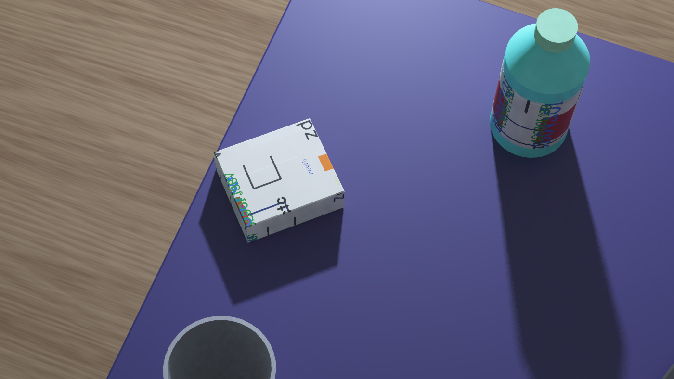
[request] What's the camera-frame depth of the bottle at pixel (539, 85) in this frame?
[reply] Approximately 99.4 centimeters
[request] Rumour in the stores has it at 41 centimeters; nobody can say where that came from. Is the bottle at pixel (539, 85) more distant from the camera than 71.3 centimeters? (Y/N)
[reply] Y
